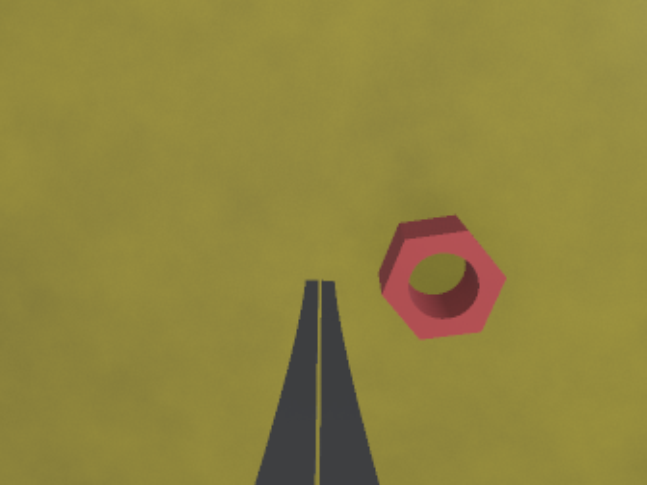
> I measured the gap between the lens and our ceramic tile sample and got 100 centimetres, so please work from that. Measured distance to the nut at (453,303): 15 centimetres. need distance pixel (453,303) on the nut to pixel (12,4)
roughly 15.4 centimetres
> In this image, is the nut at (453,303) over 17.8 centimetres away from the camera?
no
